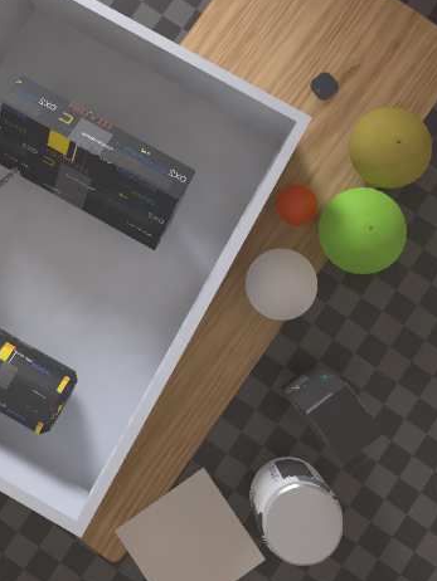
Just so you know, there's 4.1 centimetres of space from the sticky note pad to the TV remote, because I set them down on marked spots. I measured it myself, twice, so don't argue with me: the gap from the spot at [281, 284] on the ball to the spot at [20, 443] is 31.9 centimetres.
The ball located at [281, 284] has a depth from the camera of 97 centimetres.
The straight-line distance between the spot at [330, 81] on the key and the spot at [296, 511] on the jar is 44.6 centimetres.
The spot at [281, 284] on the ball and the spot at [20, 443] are 31.9 centimetres apart.
